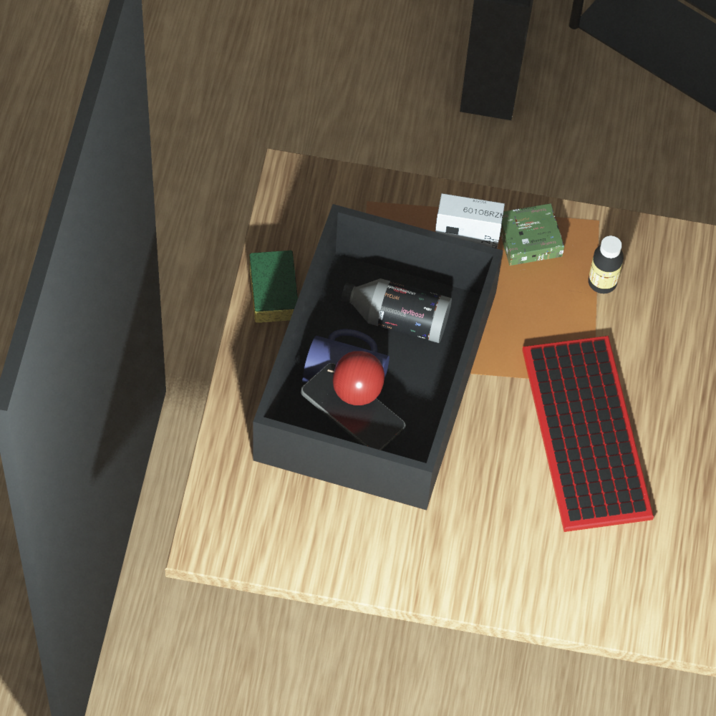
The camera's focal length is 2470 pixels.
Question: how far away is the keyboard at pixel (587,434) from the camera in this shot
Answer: 11.7 feet, roughly.

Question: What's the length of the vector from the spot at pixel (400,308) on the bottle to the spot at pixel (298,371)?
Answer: About 0.6 feet, straight-line.

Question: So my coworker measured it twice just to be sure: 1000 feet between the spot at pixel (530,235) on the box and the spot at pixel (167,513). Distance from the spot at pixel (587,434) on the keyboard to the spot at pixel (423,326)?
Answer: About 0.9 feet, straight-line.

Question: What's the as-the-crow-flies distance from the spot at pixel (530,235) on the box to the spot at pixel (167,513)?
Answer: It looks closer to 3.5 feet, so I'd double-check that 1000 feet.

